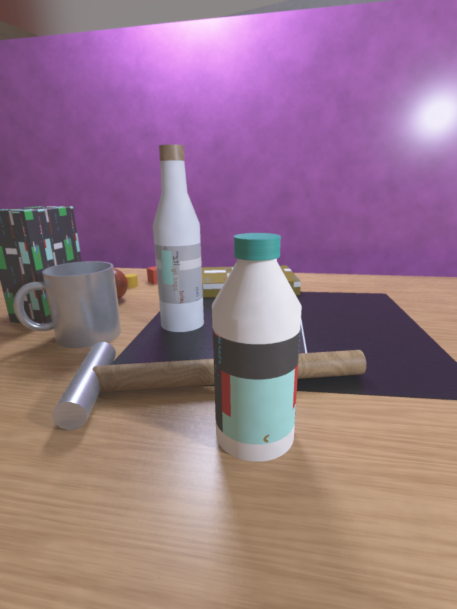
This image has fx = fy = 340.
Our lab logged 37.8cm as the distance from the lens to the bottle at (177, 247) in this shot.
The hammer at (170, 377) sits 28.5cm from the camera.
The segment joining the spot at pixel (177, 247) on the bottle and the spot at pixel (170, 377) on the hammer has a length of 15.5cm.
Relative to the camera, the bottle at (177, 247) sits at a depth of 37.8cm.
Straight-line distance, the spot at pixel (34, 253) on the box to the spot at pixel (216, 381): 31.5cm.
